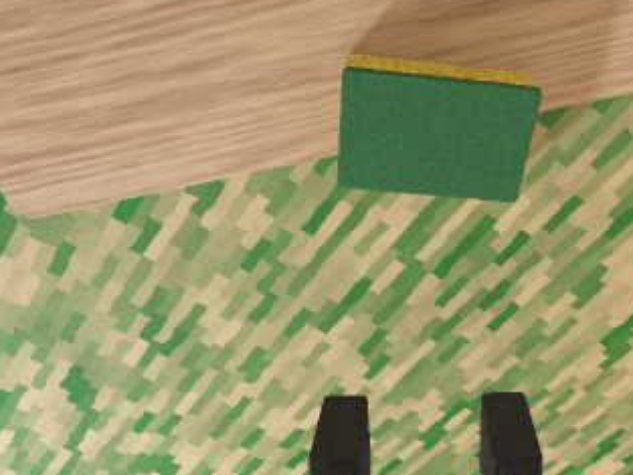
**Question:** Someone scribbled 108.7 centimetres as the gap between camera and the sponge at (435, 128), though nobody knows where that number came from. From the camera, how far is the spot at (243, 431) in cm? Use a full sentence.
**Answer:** Measured from the camera, the spot at (243, 431) is 52.7 centimetres away.

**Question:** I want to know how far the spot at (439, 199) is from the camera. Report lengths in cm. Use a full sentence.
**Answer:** The spot at (439, 199) has a depth from the camera of 37.7 centimetres.

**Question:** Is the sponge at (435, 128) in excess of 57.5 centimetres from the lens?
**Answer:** nope

